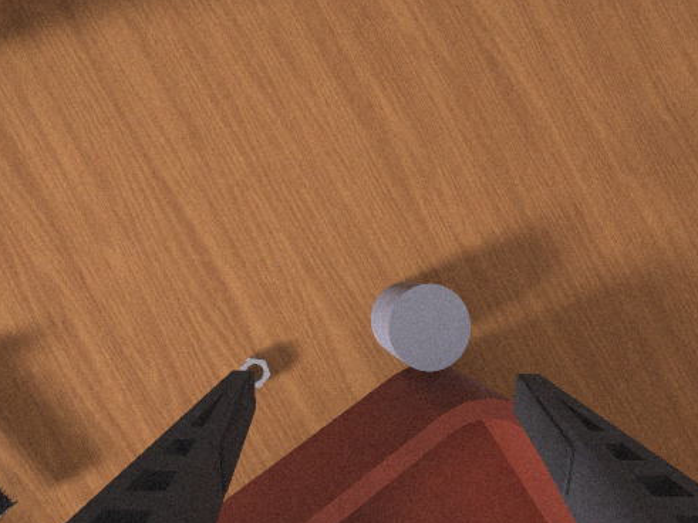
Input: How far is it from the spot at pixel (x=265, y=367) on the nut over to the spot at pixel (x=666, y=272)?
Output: 23.9cm.
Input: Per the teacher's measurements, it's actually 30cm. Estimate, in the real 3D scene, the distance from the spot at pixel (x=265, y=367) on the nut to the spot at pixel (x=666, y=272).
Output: 30cm.
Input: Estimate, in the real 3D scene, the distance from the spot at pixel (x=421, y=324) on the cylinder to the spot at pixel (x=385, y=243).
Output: 6.5cm.
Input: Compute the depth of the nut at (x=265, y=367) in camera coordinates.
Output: 25.7cm.
